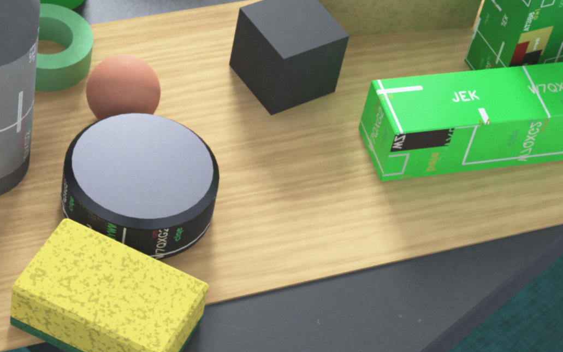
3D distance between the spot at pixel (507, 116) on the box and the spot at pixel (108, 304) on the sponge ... 27.1 cm
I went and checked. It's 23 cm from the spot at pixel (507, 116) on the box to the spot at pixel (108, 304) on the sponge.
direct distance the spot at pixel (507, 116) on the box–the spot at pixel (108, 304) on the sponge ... 23 cm
